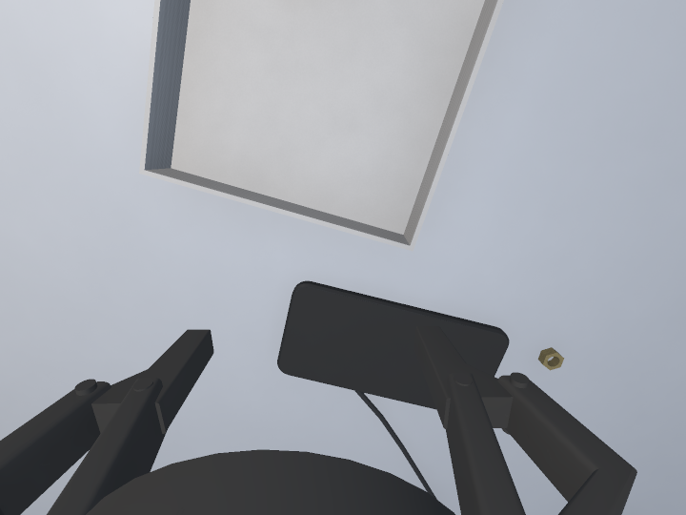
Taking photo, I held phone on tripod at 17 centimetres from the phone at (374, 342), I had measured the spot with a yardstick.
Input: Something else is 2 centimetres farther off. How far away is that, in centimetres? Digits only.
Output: 19
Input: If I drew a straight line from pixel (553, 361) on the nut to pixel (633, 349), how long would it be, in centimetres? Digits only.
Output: 4
